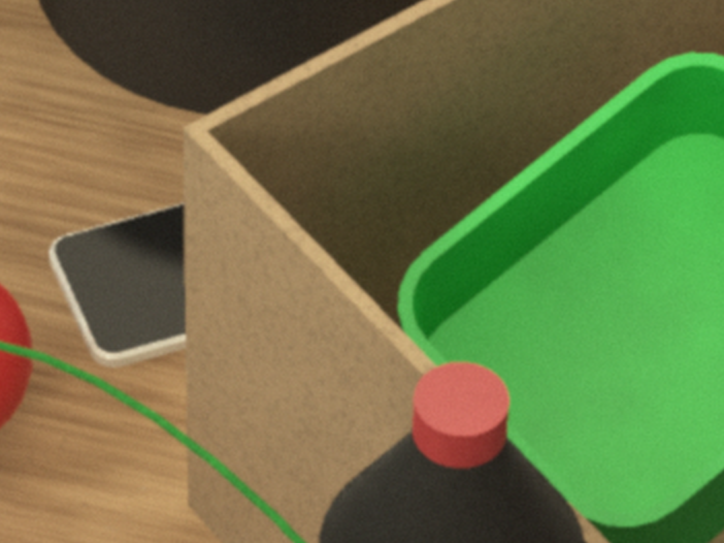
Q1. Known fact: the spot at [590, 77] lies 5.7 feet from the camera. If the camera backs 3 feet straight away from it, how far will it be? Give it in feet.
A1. 8.7 feet.

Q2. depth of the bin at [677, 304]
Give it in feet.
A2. 5.5 feet.

